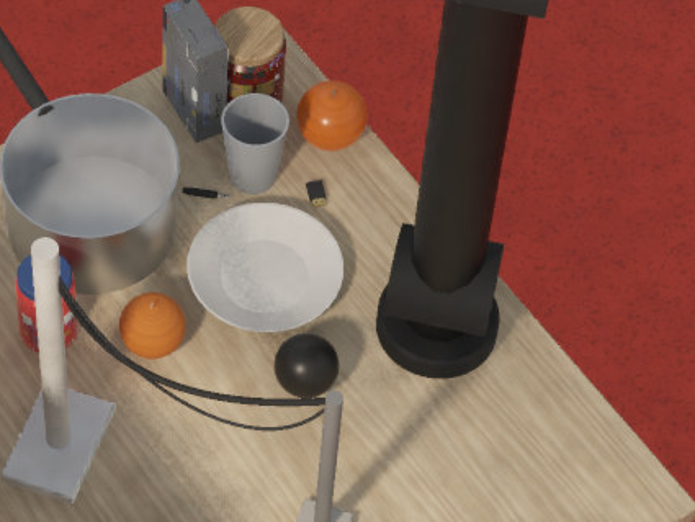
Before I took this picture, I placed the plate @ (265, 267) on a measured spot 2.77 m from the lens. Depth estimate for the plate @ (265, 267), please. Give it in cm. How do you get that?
Distance ≈ 277.0 cm (as stated)
No estimate is needed, so the answer is 277.0 cm.
